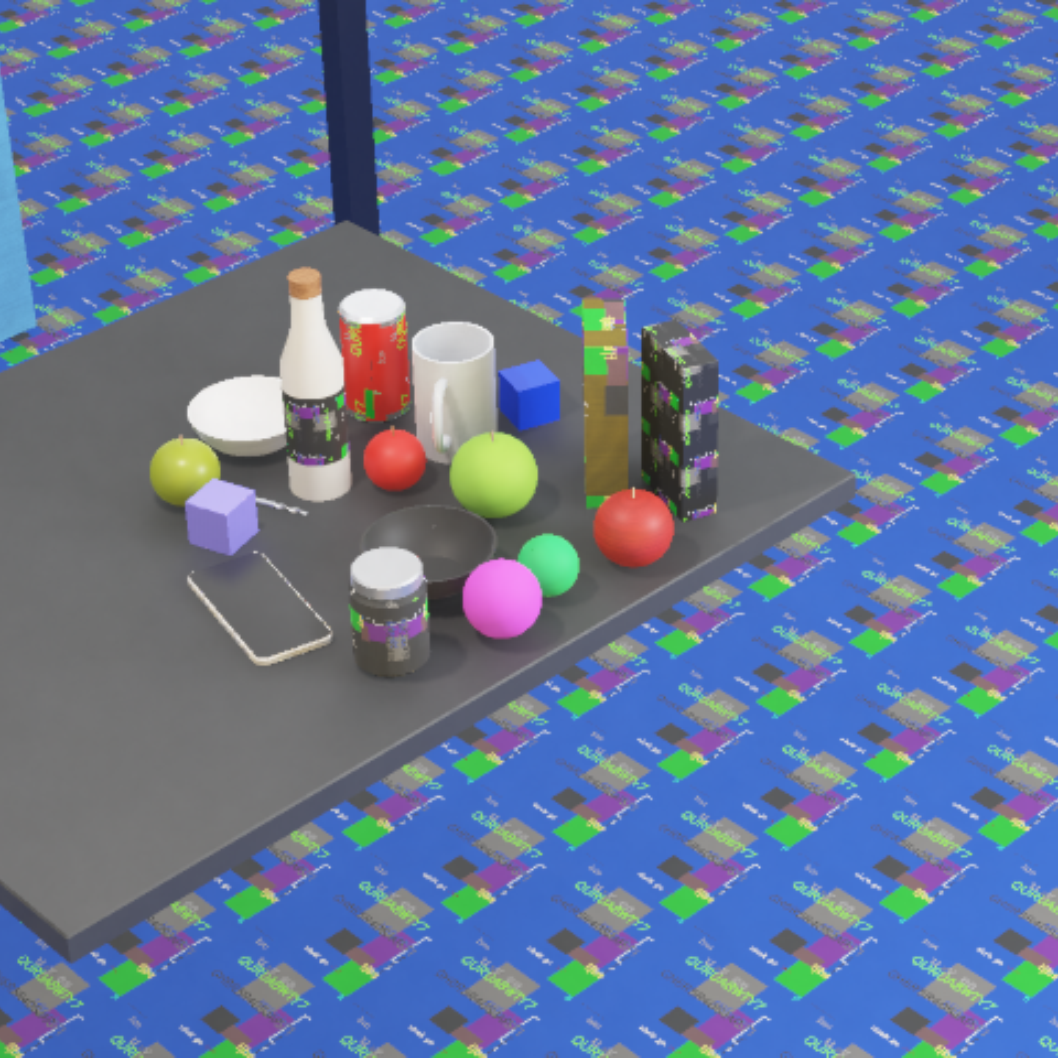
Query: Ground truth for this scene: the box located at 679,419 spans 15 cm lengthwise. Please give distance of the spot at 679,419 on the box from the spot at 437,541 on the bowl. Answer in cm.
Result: 20 cm.
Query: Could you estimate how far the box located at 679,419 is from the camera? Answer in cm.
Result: 203 cm.
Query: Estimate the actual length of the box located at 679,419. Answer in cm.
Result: 15 cm.
